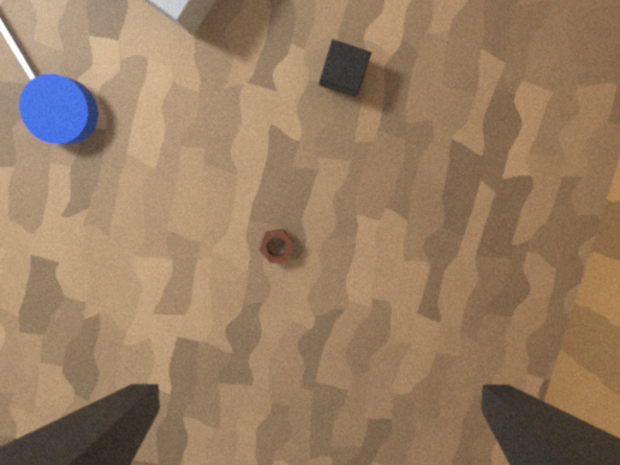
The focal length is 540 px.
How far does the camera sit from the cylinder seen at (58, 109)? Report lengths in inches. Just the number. 16.7
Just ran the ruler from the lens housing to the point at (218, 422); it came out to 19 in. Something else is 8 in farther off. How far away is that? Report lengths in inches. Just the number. 27
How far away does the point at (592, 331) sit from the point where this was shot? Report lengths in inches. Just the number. 16.8
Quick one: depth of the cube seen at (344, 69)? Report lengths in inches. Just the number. 16.1
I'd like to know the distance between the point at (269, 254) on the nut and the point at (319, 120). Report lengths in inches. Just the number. 4.6
